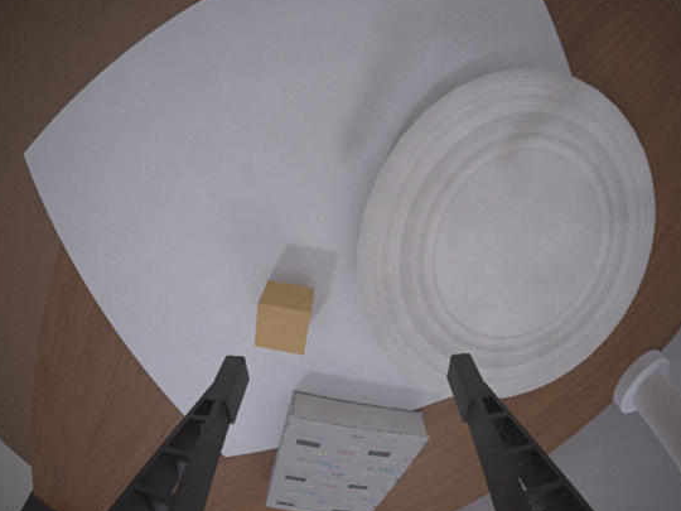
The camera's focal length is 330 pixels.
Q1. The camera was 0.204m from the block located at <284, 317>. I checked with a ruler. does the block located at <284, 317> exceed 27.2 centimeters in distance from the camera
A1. Nope.

